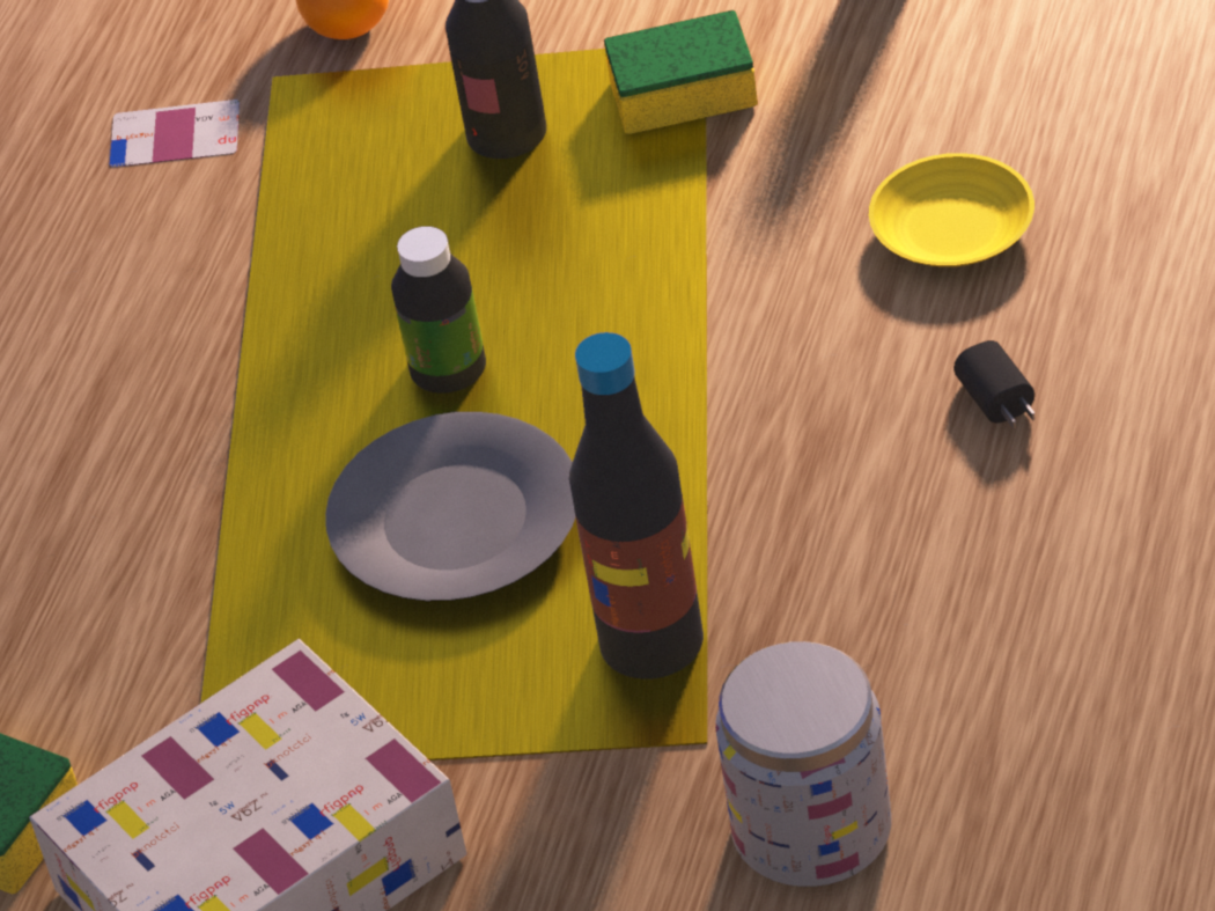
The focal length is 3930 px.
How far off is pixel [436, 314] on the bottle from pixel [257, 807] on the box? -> Roughly 1.3 feet
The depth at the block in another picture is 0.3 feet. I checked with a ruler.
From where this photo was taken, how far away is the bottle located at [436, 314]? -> Roughly 7.7 feet
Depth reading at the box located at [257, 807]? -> Roughly 6.9 feet
